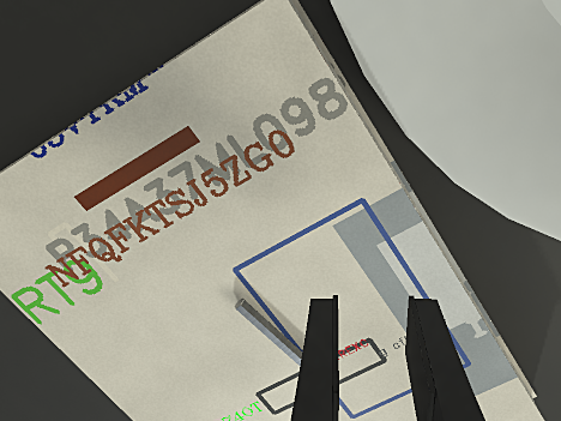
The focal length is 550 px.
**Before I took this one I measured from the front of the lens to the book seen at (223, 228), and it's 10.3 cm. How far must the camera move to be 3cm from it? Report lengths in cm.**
7.3cm

